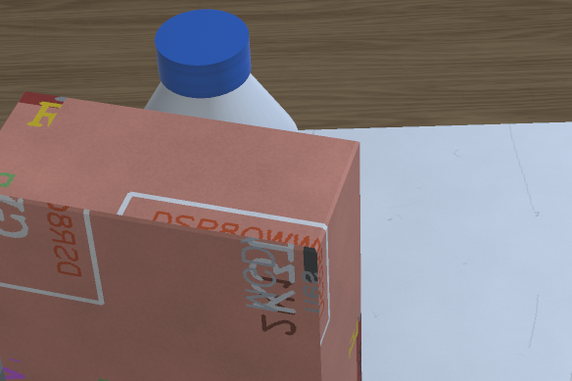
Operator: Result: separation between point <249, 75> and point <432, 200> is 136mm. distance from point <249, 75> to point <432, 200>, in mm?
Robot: 136
